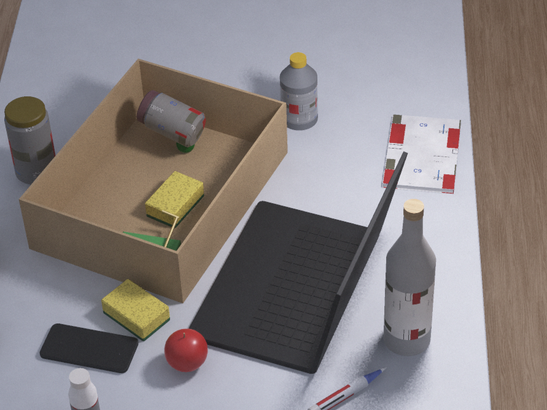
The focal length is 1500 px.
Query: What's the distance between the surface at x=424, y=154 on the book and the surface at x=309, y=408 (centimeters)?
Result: 61
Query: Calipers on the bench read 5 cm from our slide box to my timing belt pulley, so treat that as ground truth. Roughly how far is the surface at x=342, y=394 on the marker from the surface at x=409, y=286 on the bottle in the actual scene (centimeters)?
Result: 20
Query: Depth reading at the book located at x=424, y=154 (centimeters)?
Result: 270
